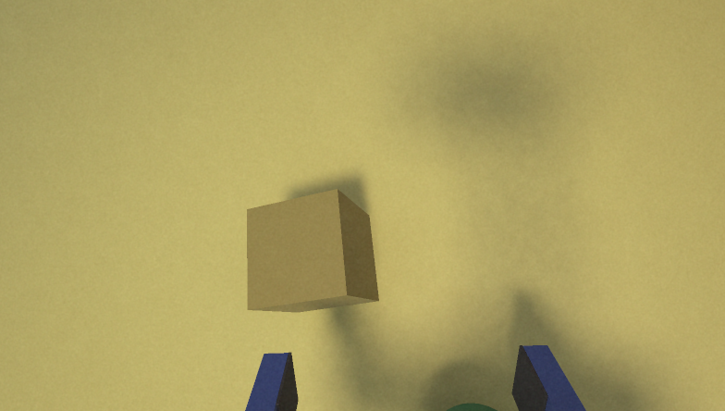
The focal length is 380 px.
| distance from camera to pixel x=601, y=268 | 17.1 centimetres |
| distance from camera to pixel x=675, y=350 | 15.4 centimetres |
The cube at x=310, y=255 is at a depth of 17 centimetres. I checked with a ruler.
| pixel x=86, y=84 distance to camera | 33.8 centimetres |
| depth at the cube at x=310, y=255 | 17 centimetres |
